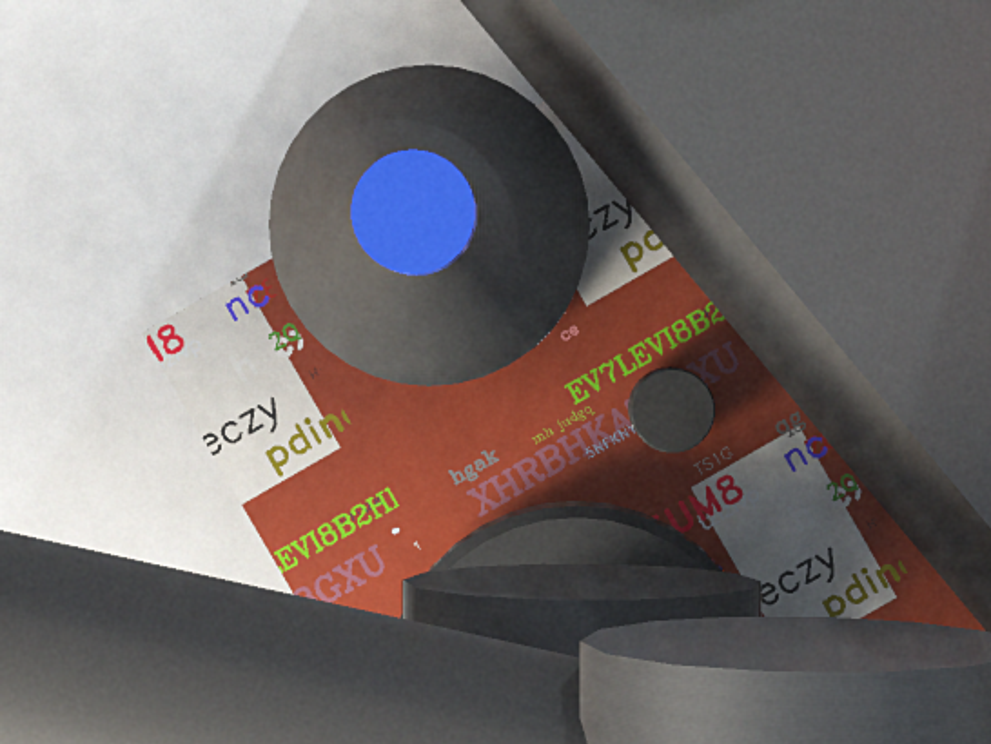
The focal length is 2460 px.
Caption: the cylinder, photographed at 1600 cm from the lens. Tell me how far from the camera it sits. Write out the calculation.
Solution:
1600 cm can't be right, so I'll go by the picture.
True size ≈ 3.1 cm
Endpoints: (632, 390), (710, 429)
Size in pixels = sqrt((710 - 632)^2 + (429 - 390)^2) = 87 px
Distance = focal length * true size / size in pixels = 2460 * 3.1 / 87 = 87.7 cm
